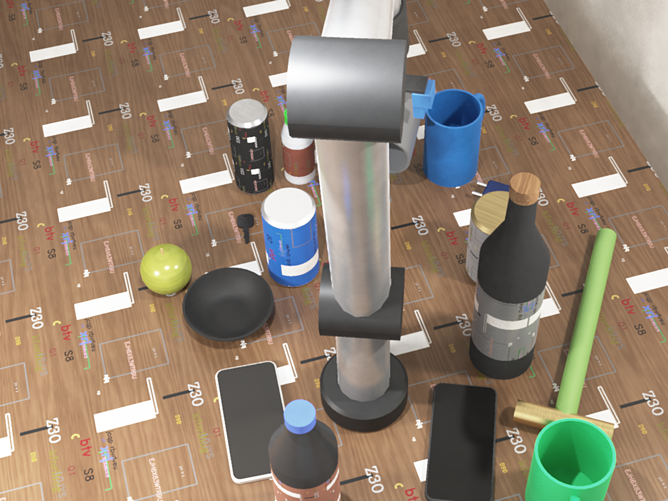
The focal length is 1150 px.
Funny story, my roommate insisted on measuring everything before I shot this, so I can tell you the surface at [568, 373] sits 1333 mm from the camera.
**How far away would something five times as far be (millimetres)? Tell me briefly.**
That would be 6665 mm.

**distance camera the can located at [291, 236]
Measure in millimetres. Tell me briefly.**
1374 mm.

